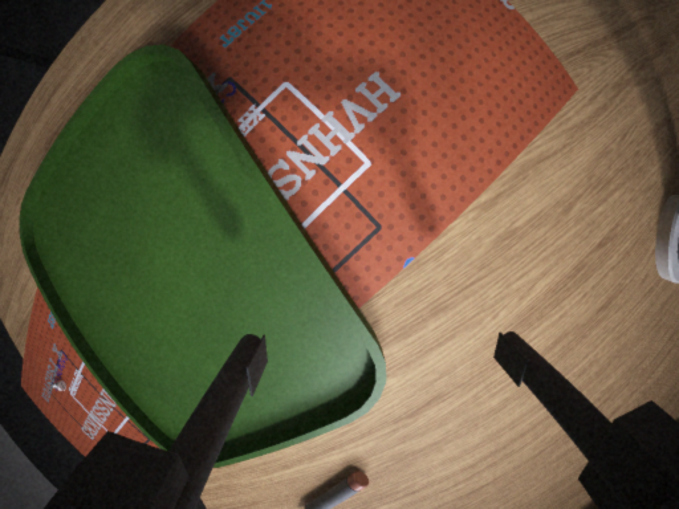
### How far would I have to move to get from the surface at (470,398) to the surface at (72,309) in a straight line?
336mm

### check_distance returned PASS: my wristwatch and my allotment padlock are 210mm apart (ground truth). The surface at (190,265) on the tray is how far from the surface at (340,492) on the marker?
226mm

